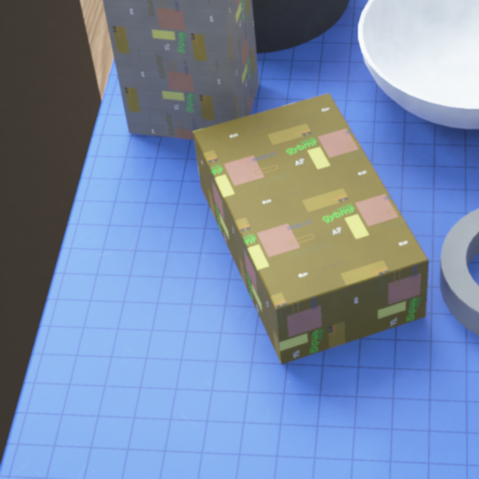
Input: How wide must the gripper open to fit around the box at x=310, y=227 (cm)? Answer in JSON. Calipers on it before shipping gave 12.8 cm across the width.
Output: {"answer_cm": 12.8}
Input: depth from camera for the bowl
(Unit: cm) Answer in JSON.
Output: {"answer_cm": 113.5}
